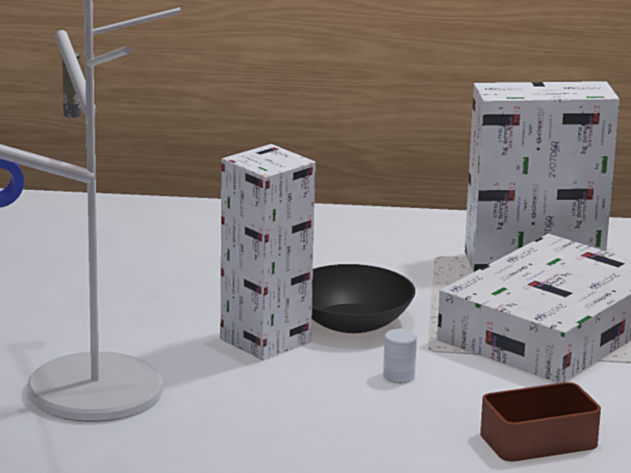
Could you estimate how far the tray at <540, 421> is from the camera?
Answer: Roughly 6.5 ft
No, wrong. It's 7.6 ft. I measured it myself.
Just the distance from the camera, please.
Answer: 7.6 ft
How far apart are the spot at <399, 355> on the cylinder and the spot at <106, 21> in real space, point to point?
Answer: Roughly 3 ft
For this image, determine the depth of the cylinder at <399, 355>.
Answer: Roughly 8.1 ft
